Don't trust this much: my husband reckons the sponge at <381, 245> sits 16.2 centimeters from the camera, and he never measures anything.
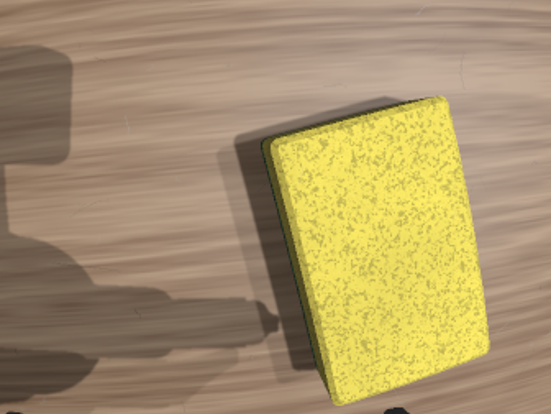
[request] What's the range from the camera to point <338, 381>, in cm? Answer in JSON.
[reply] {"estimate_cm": 16.9}
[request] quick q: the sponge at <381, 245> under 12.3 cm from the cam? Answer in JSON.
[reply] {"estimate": false}
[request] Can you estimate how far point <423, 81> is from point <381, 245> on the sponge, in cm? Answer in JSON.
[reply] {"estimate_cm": 6.8}
